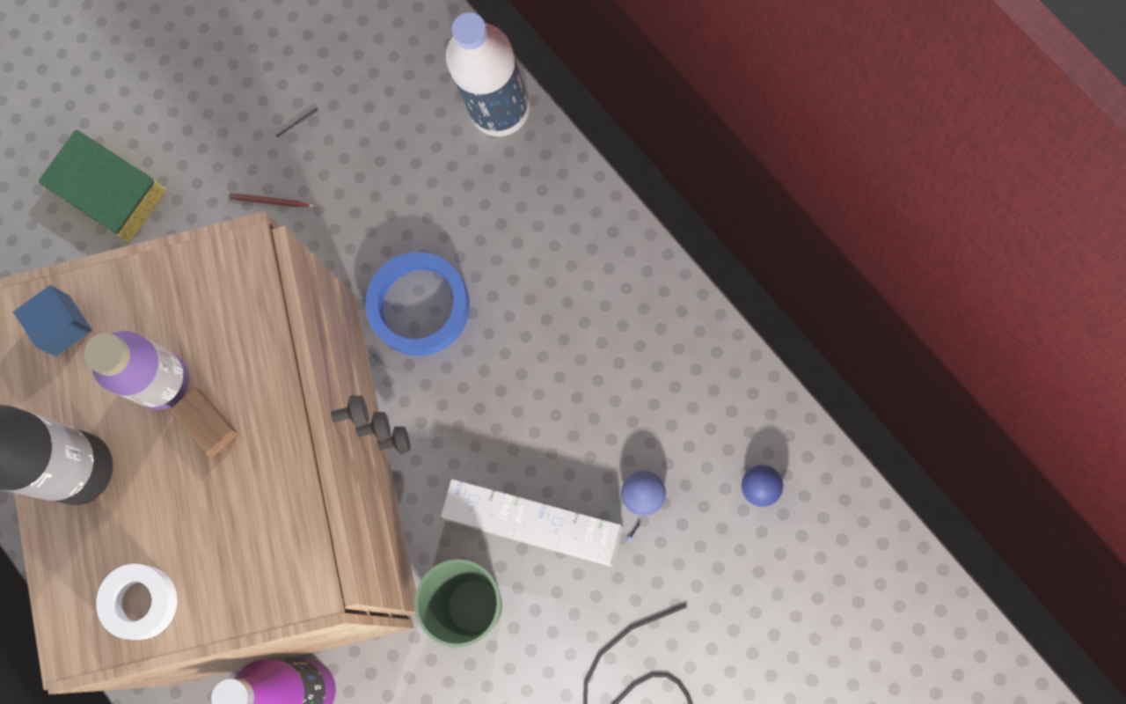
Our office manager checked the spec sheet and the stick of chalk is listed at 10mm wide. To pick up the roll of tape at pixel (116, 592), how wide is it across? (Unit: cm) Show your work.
Depth ≈ 117.4 cm
Endpoints: (97, 601), (176, 601)
Size in pixels = 176 - 97 = 79 px
Focal length ≈ 1500 px
Real size = depth · size in pixels / focal length = 117.4 · 79 / 1500 = 6.2 cm
